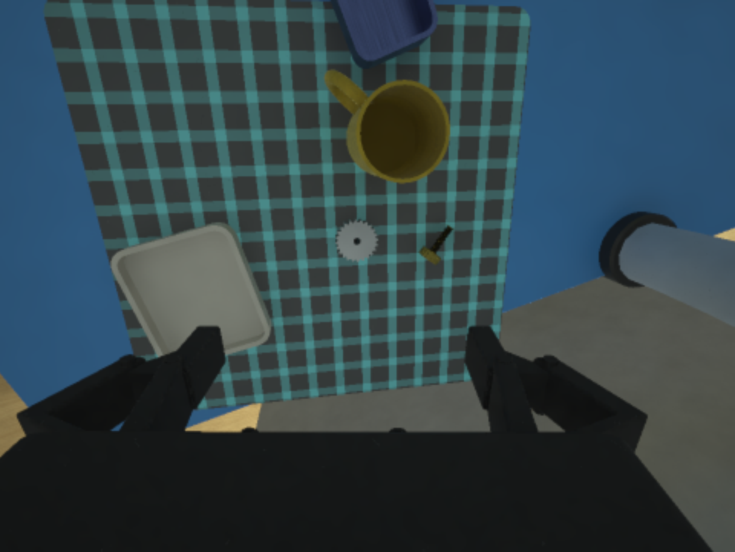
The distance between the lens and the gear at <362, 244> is 0.385 m.
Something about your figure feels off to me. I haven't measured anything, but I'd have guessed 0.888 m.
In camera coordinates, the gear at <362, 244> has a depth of 0.385 m.
